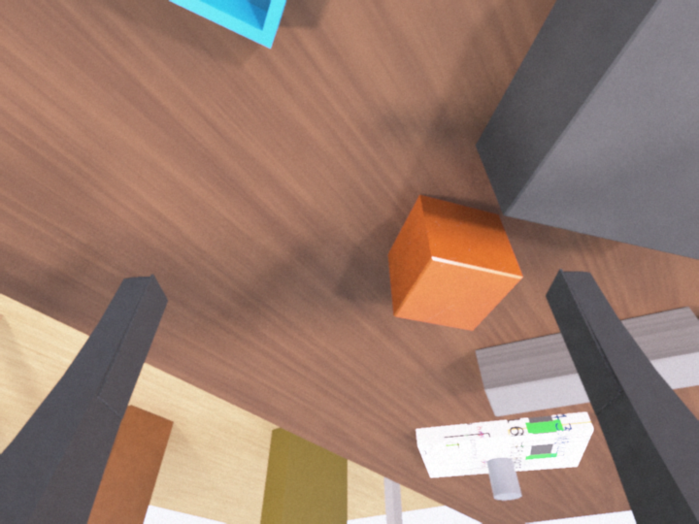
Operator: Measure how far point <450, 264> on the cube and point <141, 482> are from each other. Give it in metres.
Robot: The vector from point <450, 264> on the cube to point <141, 482> has a length of 2.818 metres.
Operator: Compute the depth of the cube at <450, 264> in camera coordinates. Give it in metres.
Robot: The camera sees the cube at <450, 264> at a depth of 0.187 metres.
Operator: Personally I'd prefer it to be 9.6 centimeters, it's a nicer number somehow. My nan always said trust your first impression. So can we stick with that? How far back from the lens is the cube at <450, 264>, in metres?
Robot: Seen from the camera, the cube at <450, 264> lies at a depth of 0.187 metres.
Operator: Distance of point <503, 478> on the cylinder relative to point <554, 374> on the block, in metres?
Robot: Taking depth into account, point <554, 374> on the block and point <503, 478> on the cylinder are 0.231 metres apart.
